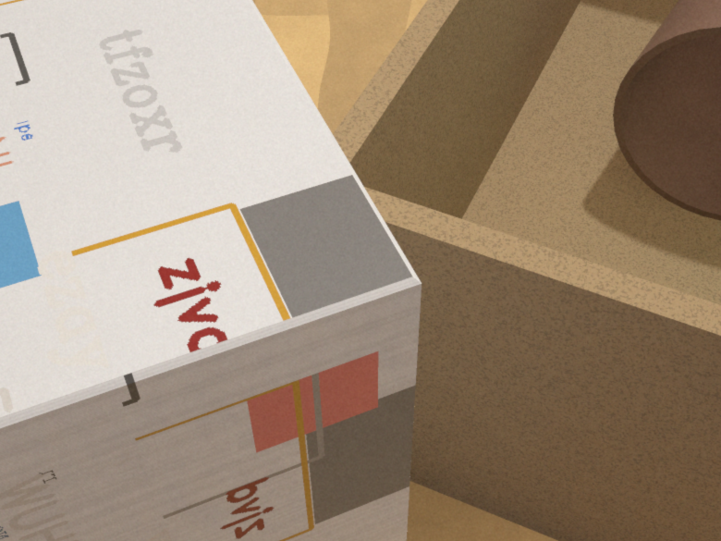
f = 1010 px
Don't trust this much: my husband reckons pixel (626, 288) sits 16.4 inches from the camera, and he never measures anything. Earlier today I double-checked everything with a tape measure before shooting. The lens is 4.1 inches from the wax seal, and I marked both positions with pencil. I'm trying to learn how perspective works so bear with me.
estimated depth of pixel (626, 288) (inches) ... 8.8
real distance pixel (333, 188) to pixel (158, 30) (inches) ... 1.6
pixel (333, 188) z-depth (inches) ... 5.1
